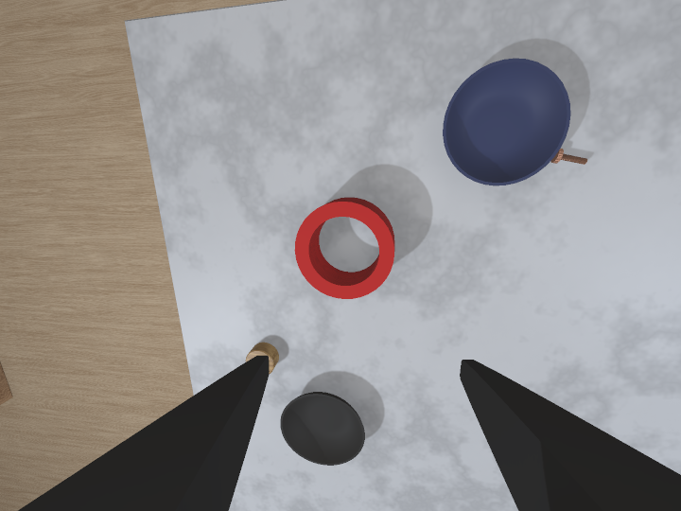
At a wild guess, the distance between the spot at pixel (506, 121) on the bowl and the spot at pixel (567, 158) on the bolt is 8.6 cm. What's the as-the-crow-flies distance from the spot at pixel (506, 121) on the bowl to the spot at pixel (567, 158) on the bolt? roughly 7 cm
